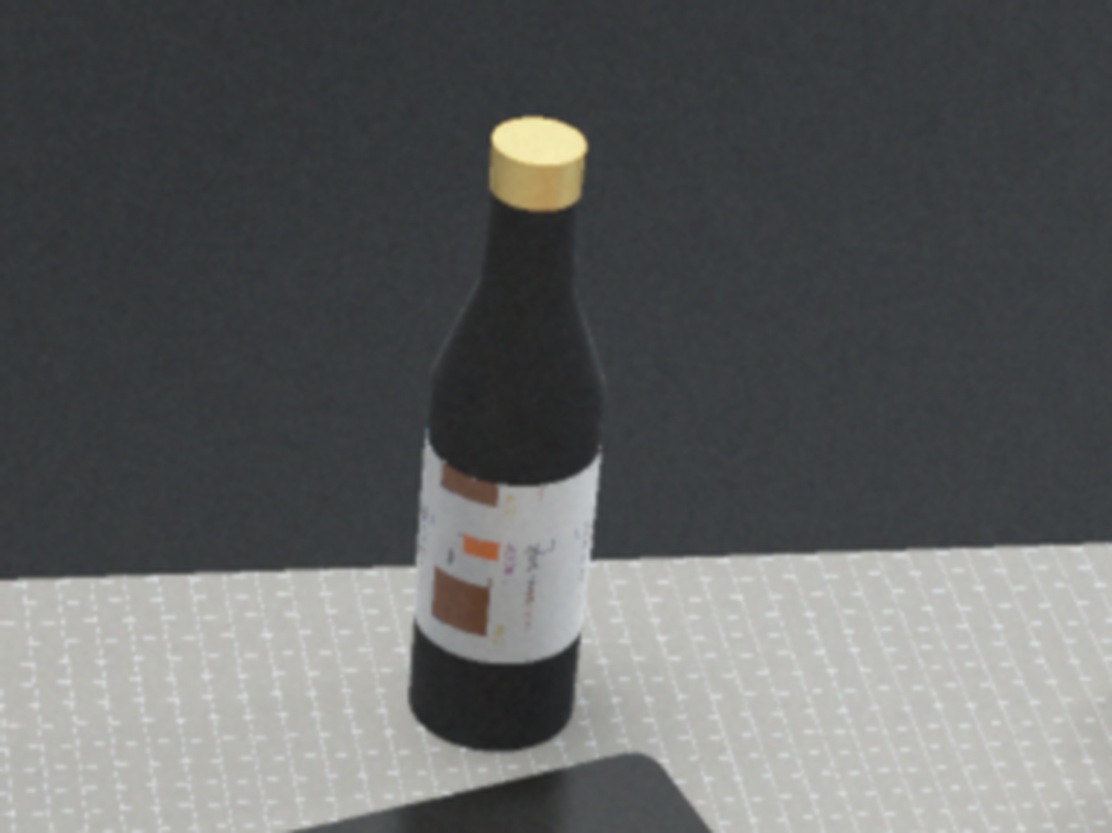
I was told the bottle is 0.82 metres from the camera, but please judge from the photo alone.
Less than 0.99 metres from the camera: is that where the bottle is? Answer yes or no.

no

